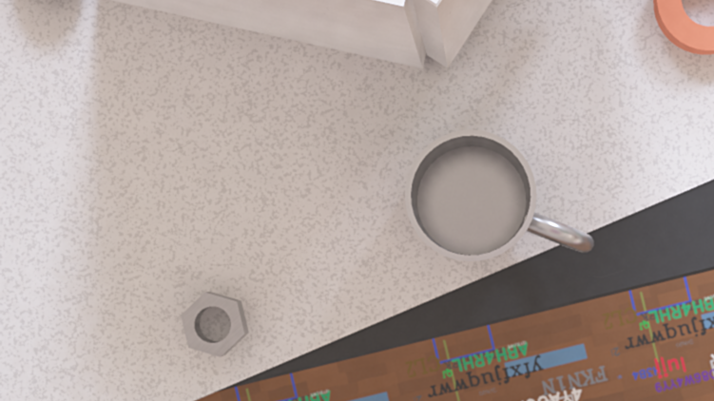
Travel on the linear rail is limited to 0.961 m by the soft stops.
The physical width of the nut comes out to 0.034 m.
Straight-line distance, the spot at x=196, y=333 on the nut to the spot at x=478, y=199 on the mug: 0.174 m.
